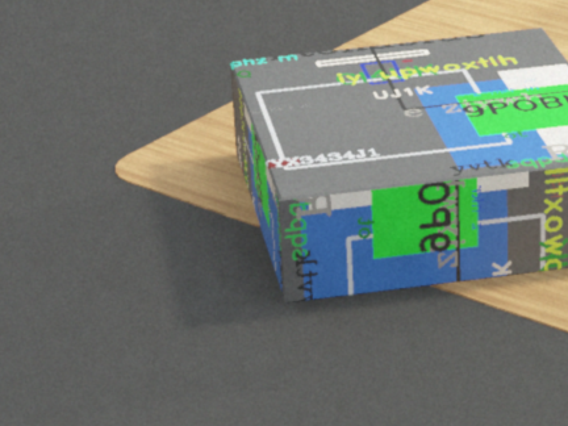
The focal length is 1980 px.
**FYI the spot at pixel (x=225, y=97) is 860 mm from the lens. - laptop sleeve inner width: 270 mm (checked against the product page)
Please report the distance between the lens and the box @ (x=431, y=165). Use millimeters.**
692 mm

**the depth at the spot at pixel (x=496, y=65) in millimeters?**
769 mm

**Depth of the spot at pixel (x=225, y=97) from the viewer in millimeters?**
860 mm

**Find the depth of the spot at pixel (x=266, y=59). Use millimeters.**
786 mm

